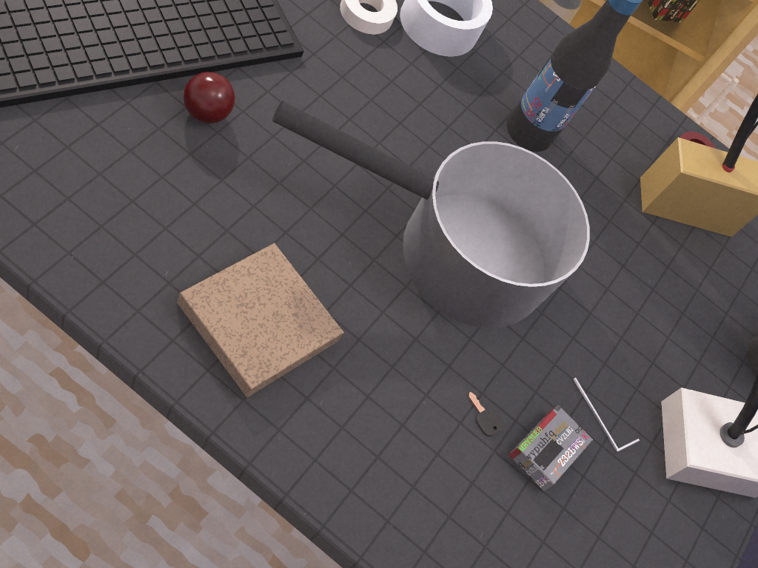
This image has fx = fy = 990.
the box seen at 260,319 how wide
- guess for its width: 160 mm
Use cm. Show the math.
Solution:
Distance ~ 92.9 cm
Endpoints: (212, 351), (305, 282)
Size in pixels = sqrt((305 - 212)**2 + (351 - 282)**2) = 116 px
Actual size = distance * size in pixels / focal length = 92.9 * 116 / 990 = 10.9 cm
